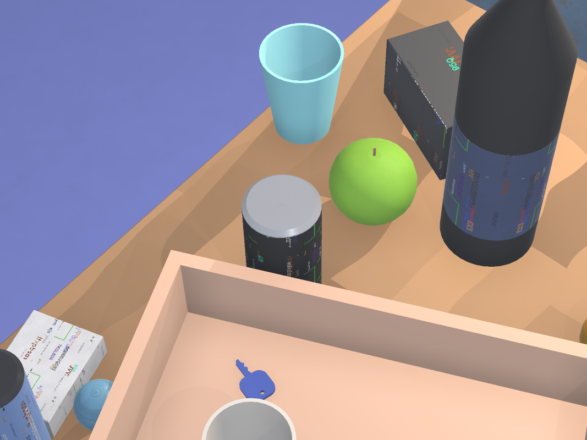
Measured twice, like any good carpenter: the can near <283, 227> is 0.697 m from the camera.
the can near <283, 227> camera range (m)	0.697
